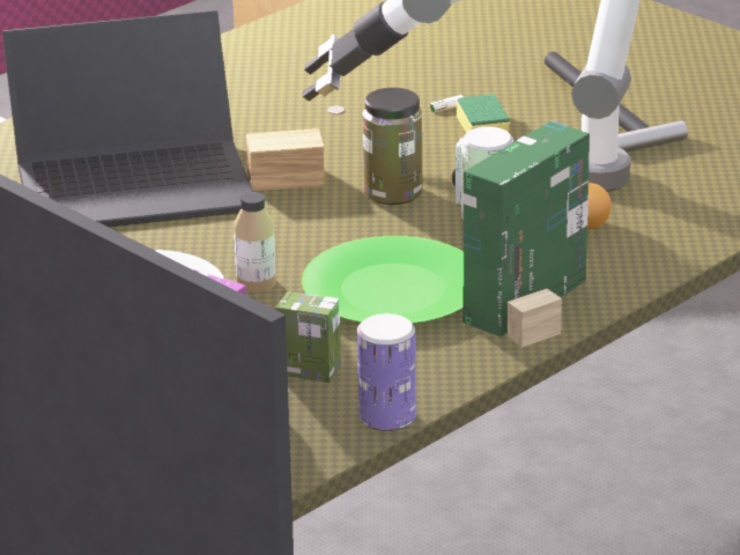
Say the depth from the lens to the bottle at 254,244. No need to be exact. 3.3 m.
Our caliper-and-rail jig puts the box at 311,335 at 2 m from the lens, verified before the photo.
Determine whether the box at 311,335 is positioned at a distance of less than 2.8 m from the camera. Yes.
